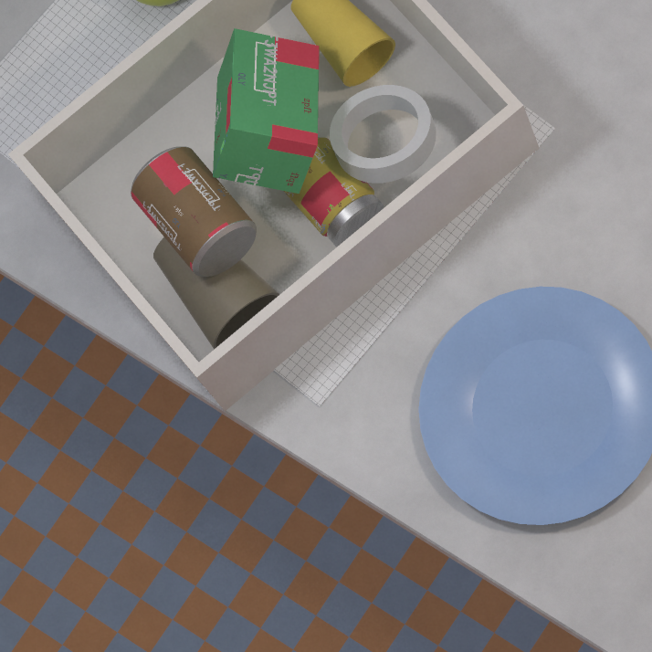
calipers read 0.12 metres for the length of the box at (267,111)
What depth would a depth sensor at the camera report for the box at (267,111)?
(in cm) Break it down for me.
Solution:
Real size ≈ 12.0 cm (your figure)
Edges: (263, 187), (270, 36)
Apparent size = √((270 - 263)² + (187 - 36)²) = 151 px
Focal length ≈ 3230 px
Distance from the camera = focal length · real size / apparent size = 3230 · 12.0 / 151 = 256.7 cm
